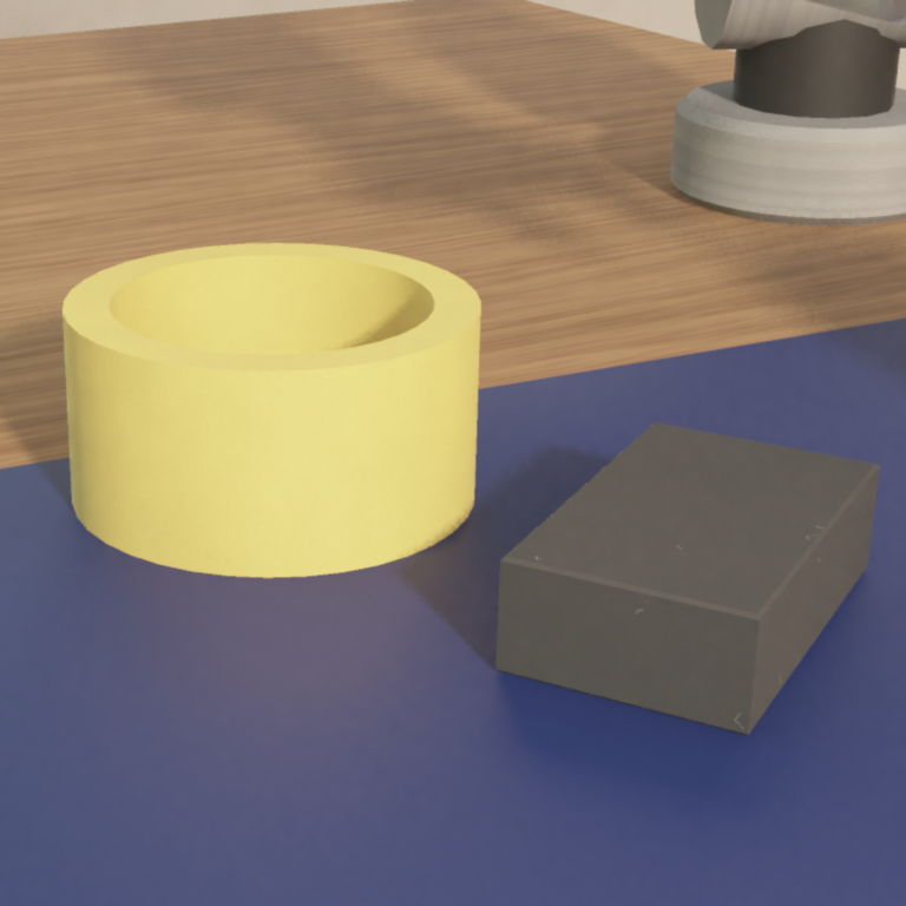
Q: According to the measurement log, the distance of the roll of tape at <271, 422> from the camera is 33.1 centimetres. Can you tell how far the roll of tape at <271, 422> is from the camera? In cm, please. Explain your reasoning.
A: Depth = 33.1 cm (your figure)
Answer: 33.1 cm
